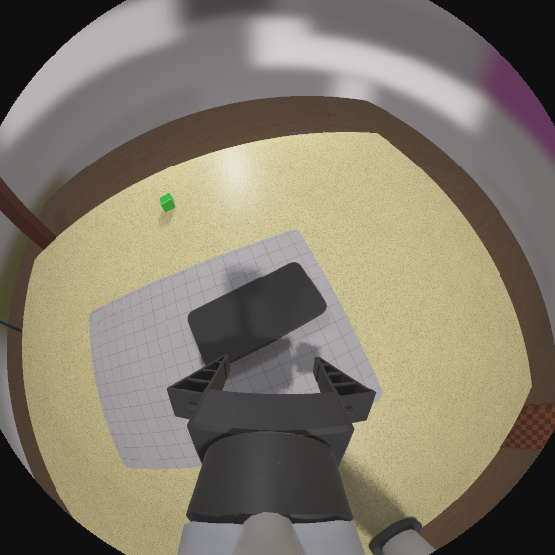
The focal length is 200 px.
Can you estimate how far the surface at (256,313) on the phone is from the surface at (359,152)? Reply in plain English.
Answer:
Around 45.4 cm.
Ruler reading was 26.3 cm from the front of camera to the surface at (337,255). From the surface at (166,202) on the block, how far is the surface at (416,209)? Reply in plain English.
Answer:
I get 47.3 cm.
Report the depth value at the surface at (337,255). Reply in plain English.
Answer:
That's 26.3 cm.
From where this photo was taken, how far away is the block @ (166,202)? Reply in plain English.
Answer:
Depth: 28.7 cm.
